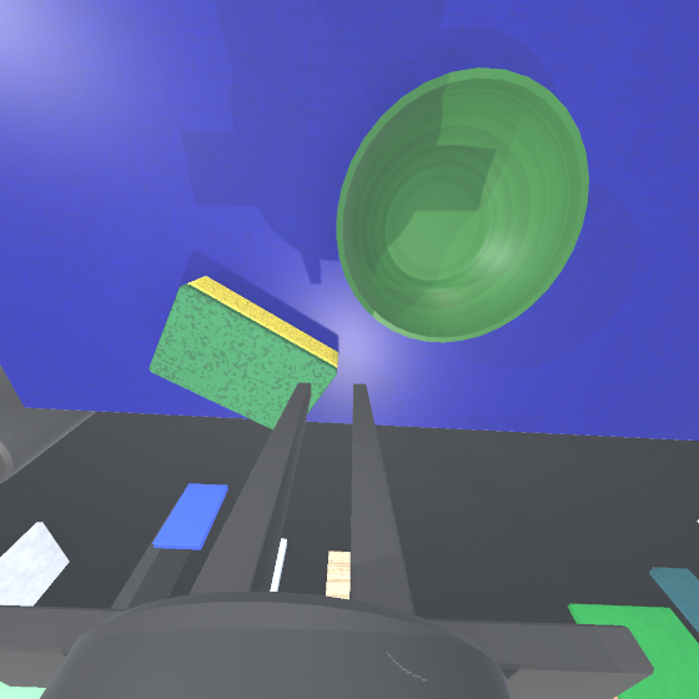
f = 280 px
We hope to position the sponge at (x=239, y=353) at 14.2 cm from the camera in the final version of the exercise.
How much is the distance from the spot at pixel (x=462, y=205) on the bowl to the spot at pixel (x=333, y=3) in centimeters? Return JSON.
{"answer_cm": 10.9}
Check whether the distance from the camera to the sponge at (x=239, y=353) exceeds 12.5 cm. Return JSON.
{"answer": true}
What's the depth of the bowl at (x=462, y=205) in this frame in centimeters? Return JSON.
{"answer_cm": 15.8}
